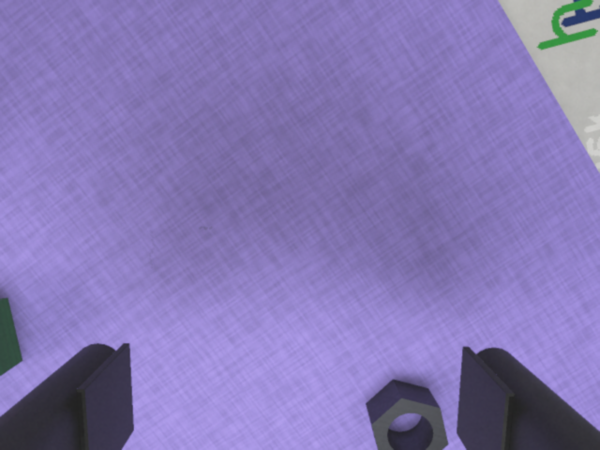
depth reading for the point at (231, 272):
15 centimetres.
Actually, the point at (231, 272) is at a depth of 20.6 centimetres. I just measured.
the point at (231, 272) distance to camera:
20.6 centimetres.
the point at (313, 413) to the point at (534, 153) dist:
17.9 centimetres.
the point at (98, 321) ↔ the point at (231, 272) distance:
7.5 centimetres.
